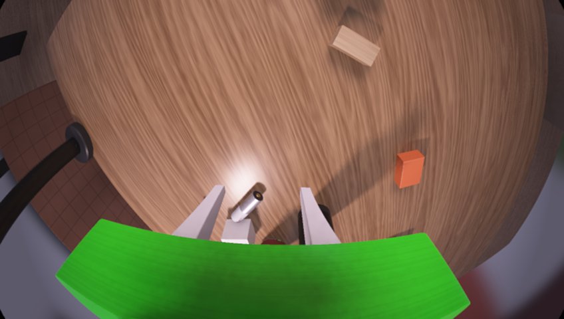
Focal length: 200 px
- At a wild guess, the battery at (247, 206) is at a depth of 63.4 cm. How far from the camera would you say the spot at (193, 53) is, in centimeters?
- 20.3 cm
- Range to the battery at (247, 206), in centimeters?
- 30.4 cm
